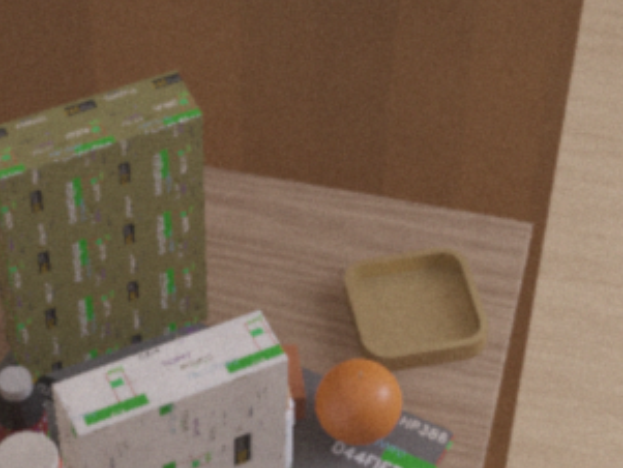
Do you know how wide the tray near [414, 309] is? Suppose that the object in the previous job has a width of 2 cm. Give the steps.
Distance ≈ 219.4 cm
Opposite edges: (350, 320), (479, 298)
Size in the image = √((479 − 350)² + (320 − 298)²) = 131 px
Focal length ≈ 2230 px
Real size = distance × size in the image ÷ focal length = 219.4 × 131 ÷ 2230 = 12.9 cm
